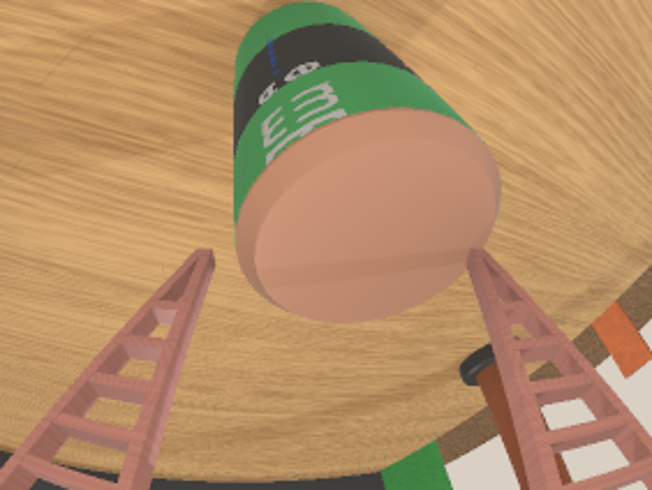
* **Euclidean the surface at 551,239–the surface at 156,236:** 31.8cm
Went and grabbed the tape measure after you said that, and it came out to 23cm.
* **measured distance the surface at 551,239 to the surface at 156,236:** 23cm
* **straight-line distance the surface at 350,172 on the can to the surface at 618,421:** 5.1cm
